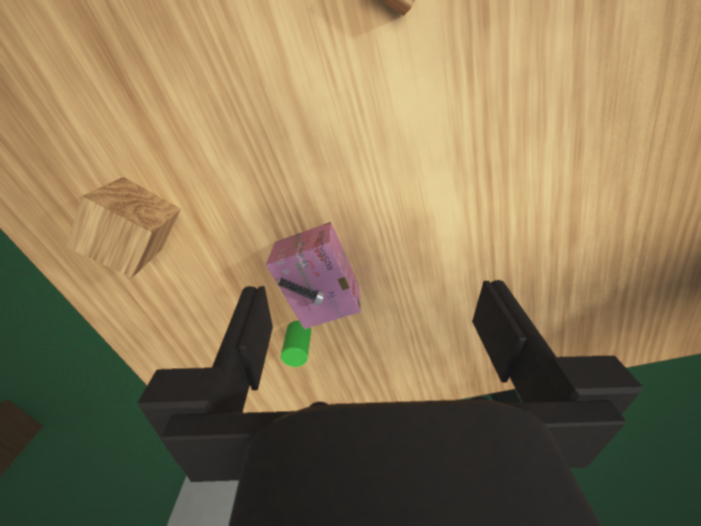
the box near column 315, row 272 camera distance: 25.9 centimeters
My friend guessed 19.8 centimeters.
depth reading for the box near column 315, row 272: 25.9 centimeters
